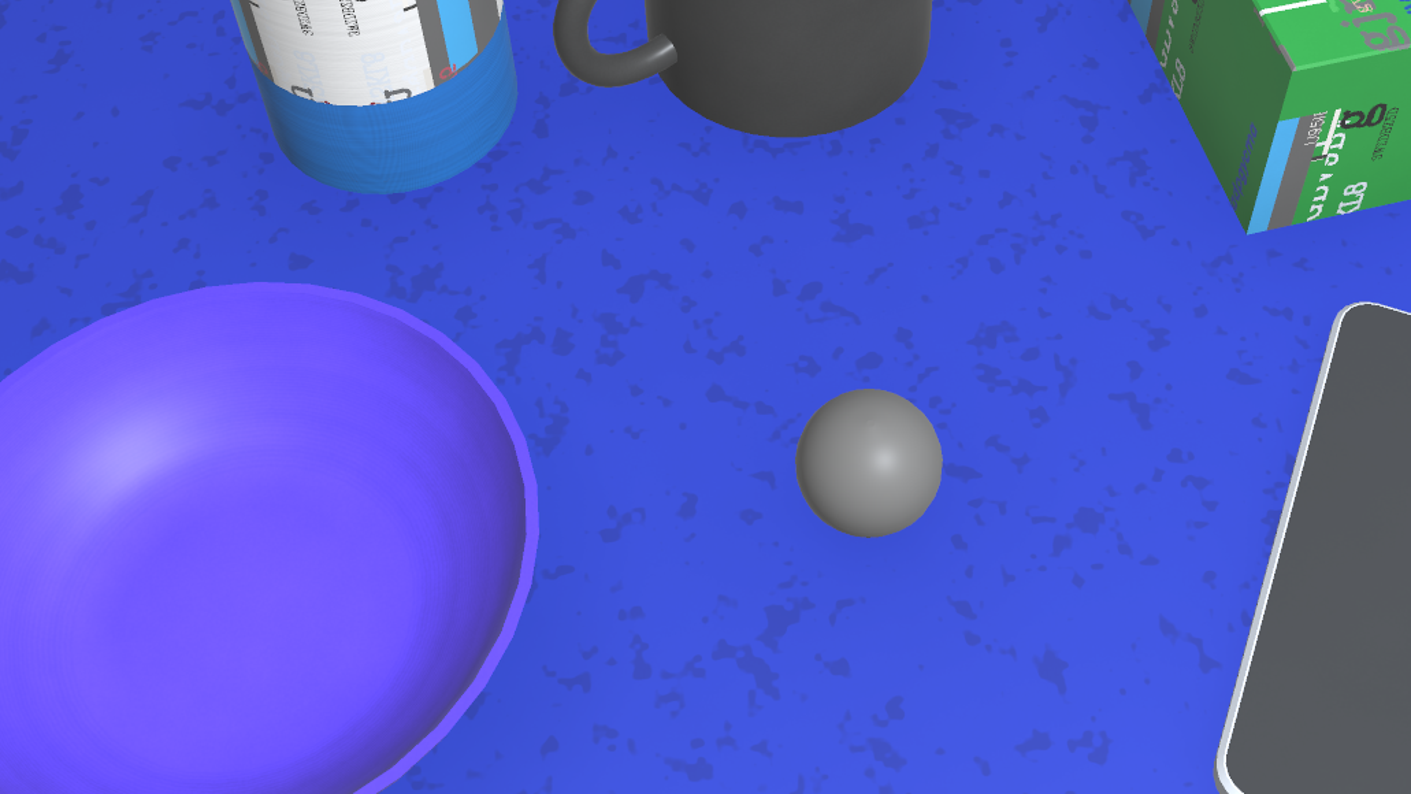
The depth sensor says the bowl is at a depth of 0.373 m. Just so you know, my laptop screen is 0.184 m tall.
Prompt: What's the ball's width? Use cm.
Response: 2.7 centimetres

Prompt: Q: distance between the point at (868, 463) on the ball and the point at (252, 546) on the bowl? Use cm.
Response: 11.8 centimetres

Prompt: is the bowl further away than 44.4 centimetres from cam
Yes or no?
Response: no

